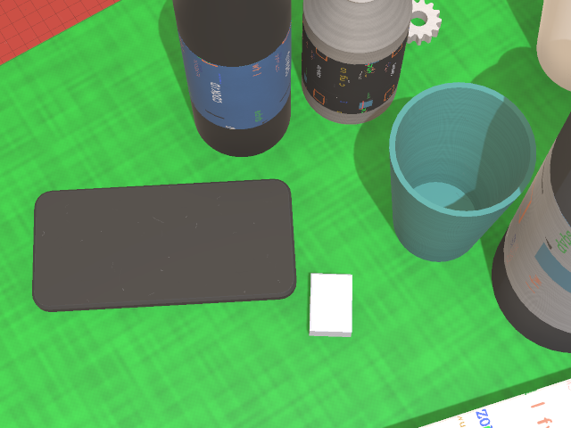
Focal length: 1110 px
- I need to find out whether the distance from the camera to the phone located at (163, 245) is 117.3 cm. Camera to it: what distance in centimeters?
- Roughly 64.7 cm.
